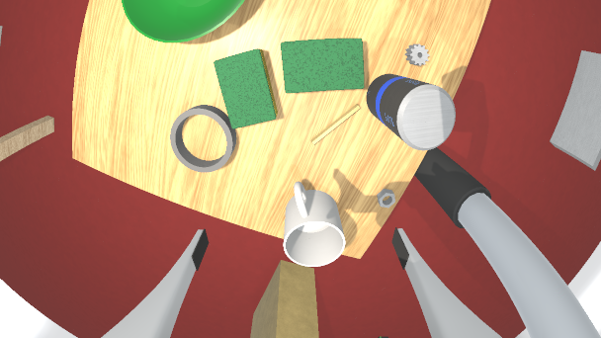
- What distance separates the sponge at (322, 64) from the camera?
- 27.8 cm.
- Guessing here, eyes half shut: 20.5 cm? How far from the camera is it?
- 27.8 cm.
